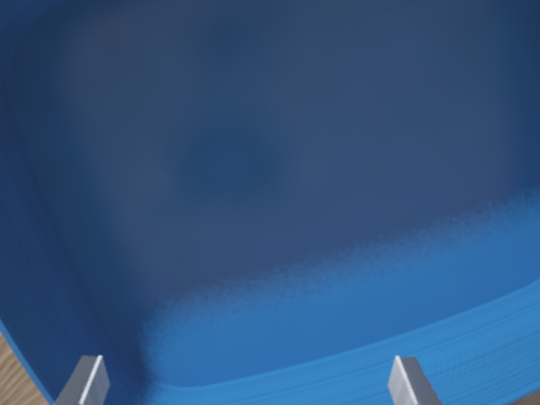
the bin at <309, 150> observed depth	17.2 cm
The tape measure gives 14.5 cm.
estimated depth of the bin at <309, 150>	14.5 cm
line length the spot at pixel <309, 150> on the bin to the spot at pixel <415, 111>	4 cm
